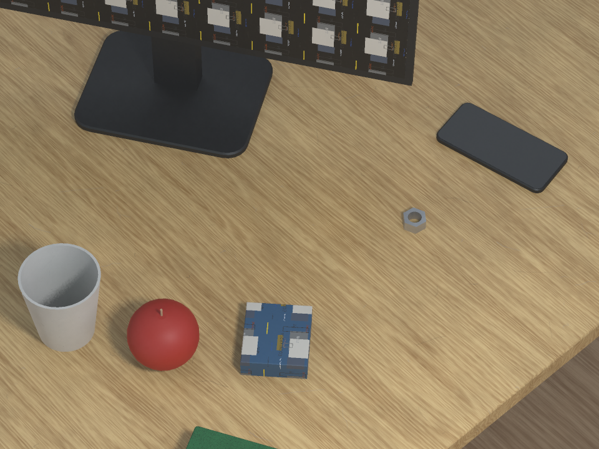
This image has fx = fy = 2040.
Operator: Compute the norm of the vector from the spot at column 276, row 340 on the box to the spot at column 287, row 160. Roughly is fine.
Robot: 1 ft
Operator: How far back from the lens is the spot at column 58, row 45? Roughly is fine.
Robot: 9 ft
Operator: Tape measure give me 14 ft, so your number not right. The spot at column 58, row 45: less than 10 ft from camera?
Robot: no
